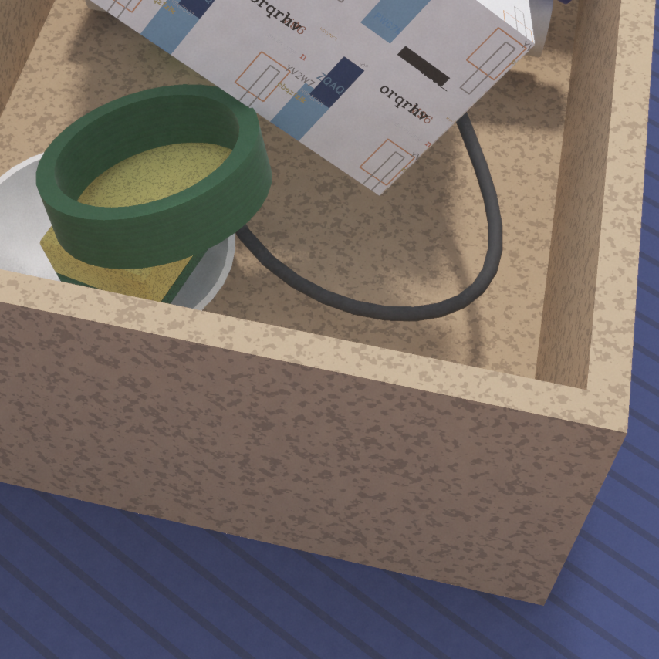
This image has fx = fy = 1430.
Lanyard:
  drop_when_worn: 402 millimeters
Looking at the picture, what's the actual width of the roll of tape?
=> 88 millimeters
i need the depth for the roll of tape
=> 531 millimeters
